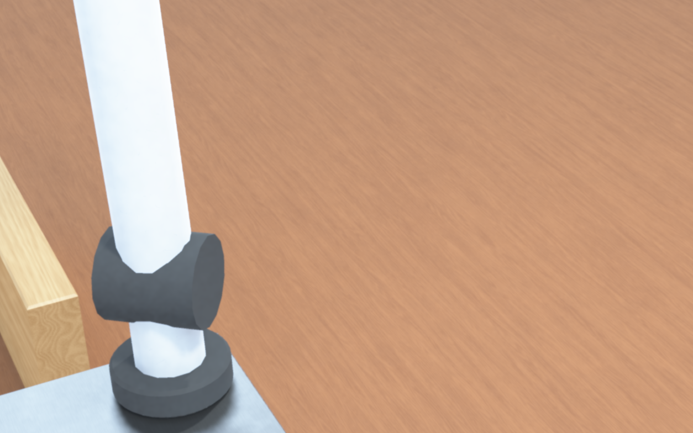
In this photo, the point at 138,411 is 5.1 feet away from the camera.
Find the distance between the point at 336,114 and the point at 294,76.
about 0.8 feet

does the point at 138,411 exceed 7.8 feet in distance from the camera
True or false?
false

